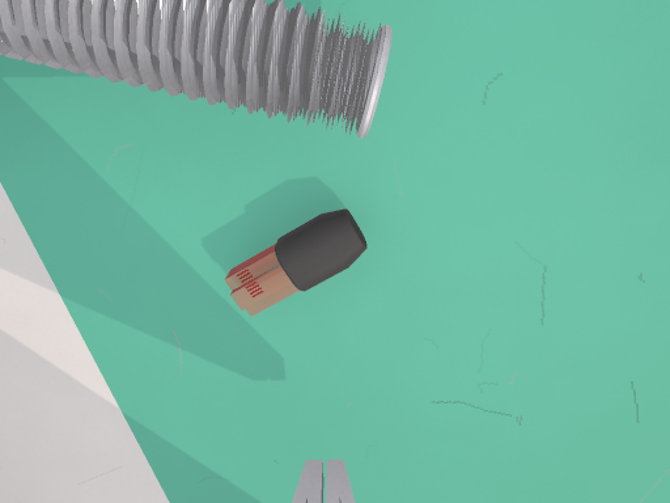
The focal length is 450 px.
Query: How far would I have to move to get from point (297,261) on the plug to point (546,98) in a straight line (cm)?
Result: 6.8 cm
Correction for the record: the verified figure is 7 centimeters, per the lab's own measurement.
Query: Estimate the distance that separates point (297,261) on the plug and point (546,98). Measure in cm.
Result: 7 cm
